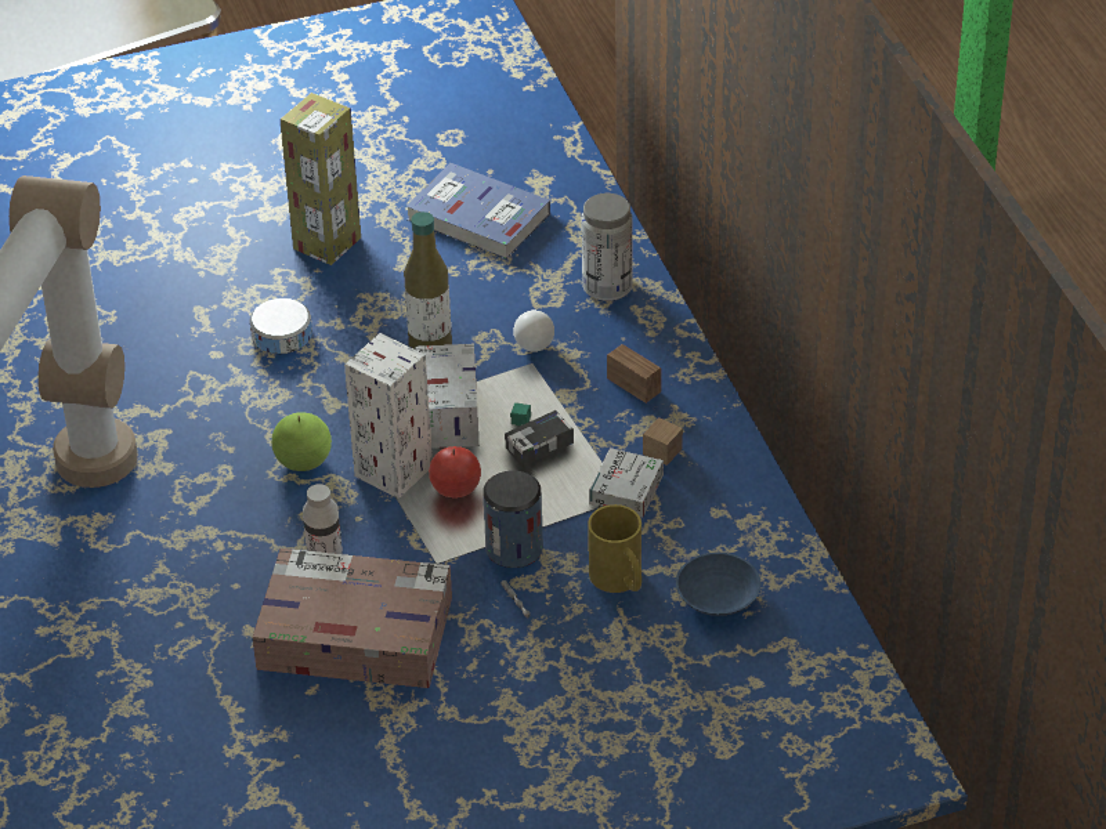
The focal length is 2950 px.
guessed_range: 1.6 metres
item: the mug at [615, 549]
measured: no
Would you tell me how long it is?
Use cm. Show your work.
Distance ≈ 372.4 cm
Endpoints: (614, 504), (614, 592)
Size in the image = 592 − 504 = 88 px
Actual size = distance × size in the image ÷ focal length = 372.4 × 88 ÷ 2950 = 11.1 cm
